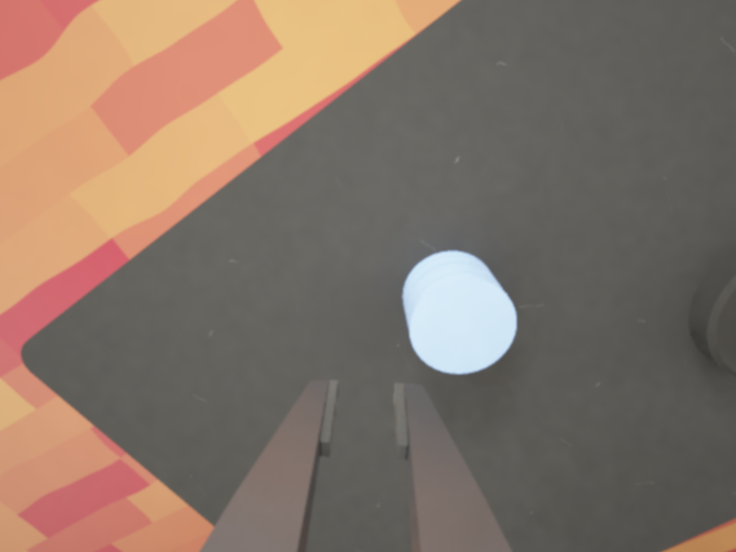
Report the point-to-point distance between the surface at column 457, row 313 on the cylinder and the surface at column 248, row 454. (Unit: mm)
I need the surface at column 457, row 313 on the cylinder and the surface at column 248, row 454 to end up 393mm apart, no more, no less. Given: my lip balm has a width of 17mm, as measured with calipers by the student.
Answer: roughly 182mm
